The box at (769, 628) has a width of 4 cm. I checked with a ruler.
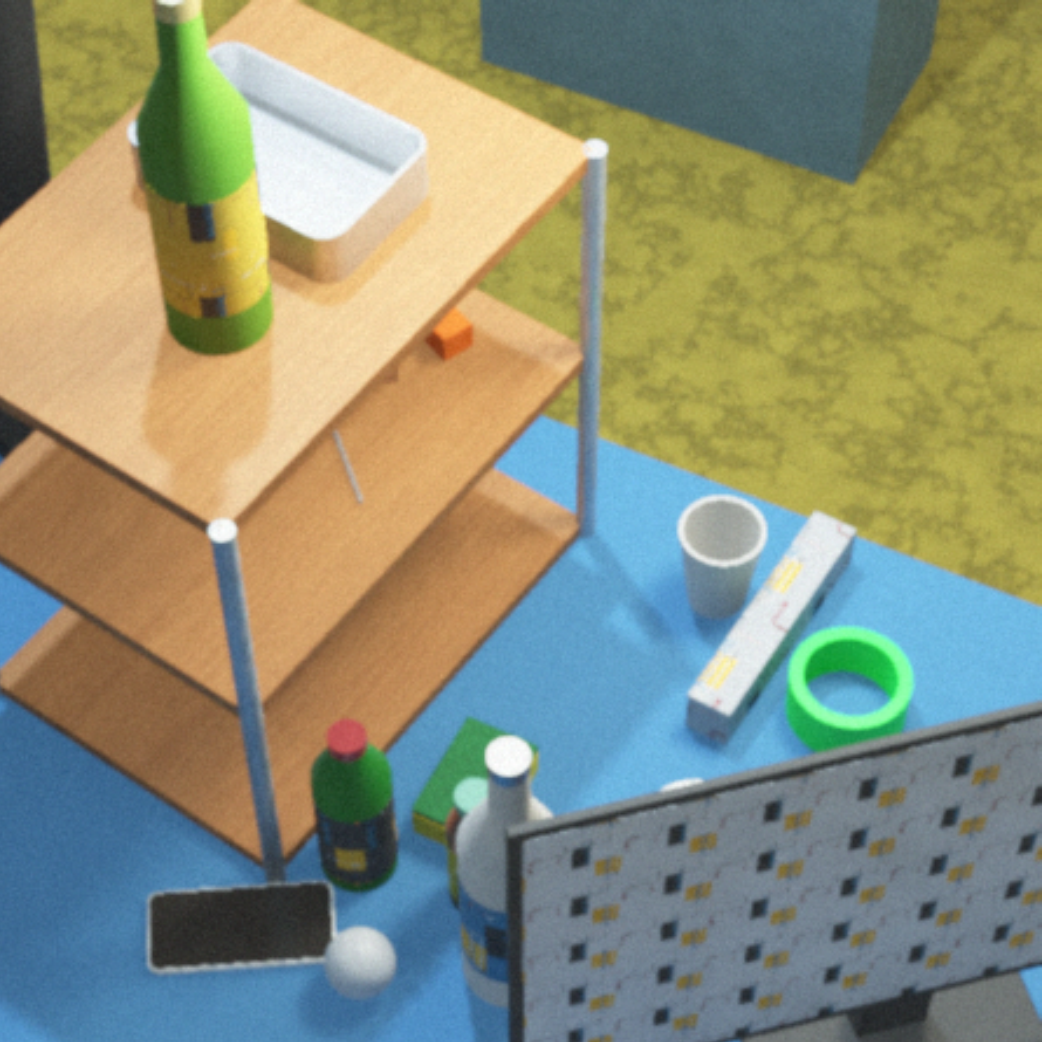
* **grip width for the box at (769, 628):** 4 cm
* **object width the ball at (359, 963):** 5 cm
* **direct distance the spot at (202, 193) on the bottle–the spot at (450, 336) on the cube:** 38 cm
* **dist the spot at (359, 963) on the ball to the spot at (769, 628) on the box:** 40 cm
